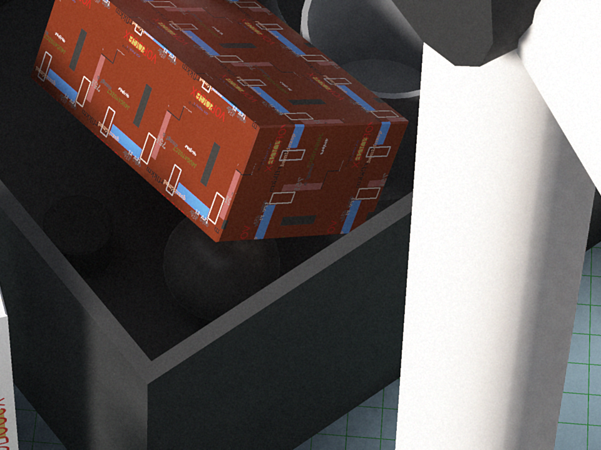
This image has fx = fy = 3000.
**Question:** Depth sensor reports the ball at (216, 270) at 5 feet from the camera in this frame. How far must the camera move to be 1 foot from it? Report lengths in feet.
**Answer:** 4

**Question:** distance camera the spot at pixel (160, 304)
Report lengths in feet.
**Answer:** 5.2

